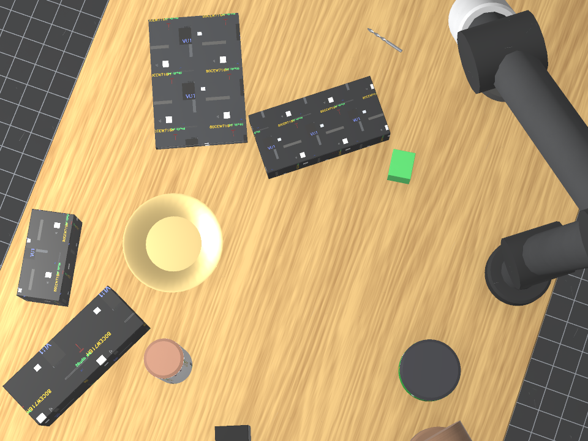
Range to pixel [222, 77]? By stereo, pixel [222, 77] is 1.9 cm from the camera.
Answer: I think there's been a mix-up: it looks like 1.9 m, not 1.9 cm.
